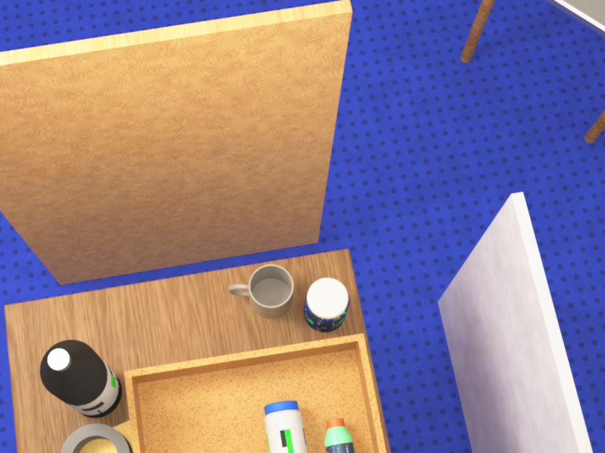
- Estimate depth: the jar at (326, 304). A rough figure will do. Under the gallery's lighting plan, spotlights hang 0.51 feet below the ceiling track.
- 5 feet.
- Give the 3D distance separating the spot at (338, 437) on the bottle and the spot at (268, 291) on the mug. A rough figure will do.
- 1 foot.
